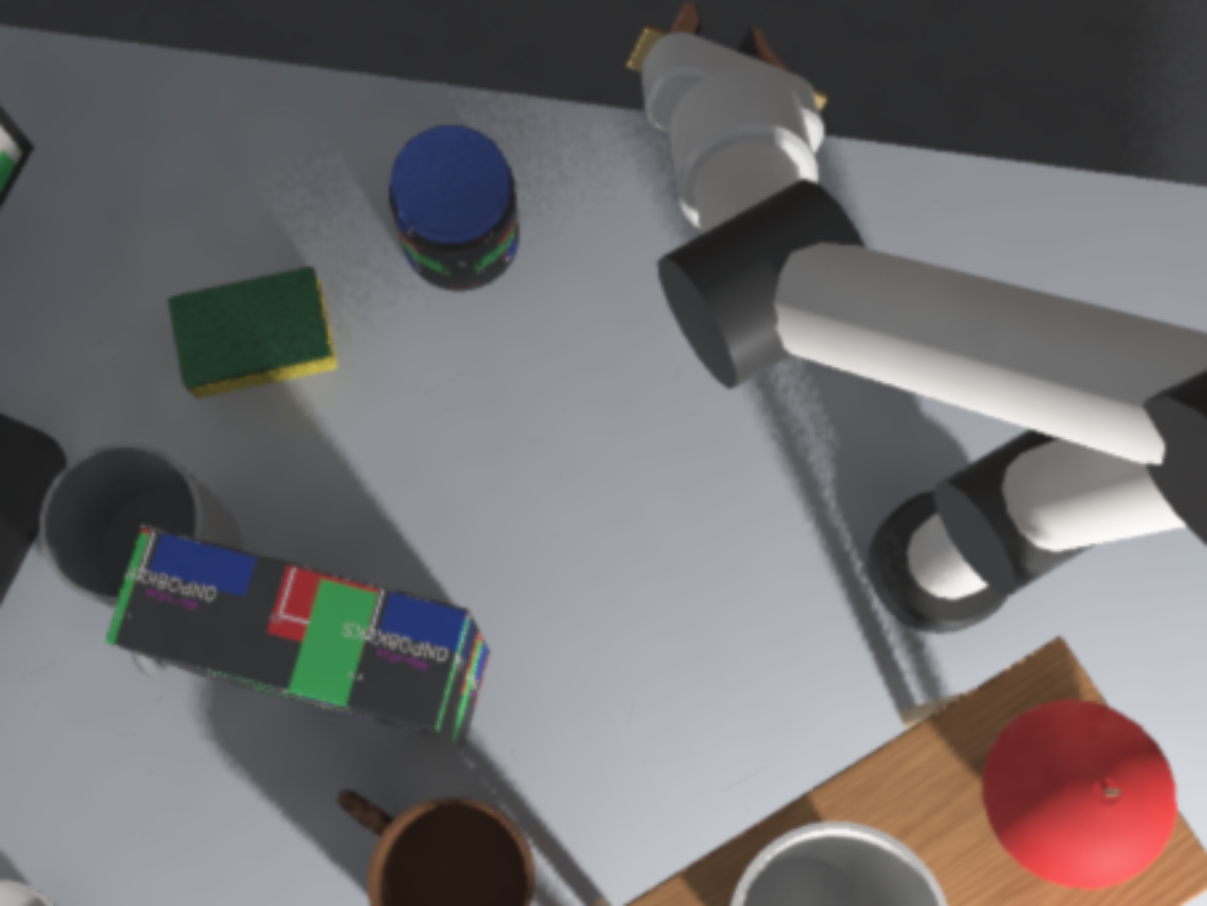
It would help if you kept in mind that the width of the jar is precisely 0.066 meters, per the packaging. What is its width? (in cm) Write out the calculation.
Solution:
True size ≈ 6.6 cm (as stated)
So the width is 6.6 cm.
